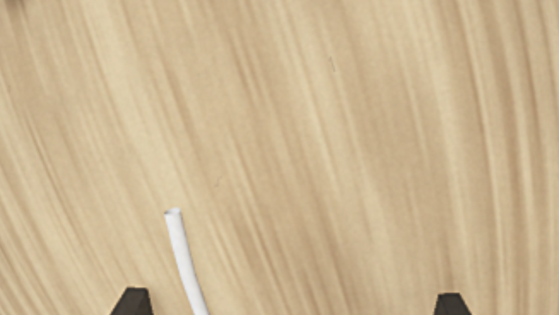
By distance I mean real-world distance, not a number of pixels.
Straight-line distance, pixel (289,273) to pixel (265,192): 31 mm.
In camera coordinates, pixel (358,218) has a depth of 131 mm.
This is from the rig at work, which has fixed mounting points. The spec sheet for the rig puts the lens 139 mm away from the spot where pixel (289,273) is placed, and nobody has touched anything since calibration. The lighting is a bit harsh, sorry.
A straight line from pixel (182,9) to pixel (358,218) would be 85 mm long.
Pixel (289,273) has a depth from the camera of 139 mm.
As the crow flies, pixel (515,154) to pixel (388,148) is 43 mm.
